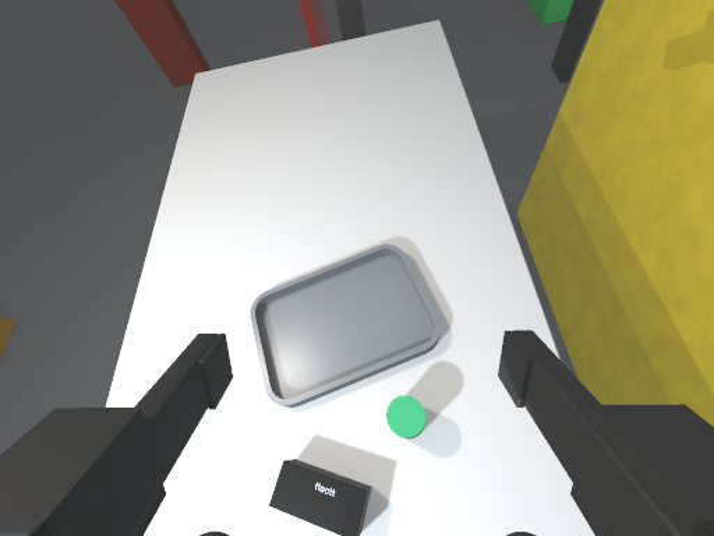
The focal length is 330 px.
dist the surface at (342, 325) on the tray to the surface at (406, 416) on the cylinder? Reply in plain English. The distance is about 13.9 centimetres.
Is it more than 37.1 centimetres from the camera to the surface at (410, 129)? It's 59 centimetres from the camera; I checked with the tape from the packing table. yes
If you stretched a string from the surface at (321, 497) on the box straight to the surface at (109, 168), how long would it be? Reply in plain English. Straight line: 237.9 centimetres.
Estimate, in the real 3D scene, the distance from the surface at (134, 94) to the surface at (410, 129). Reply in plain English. I get 262 centimetres.
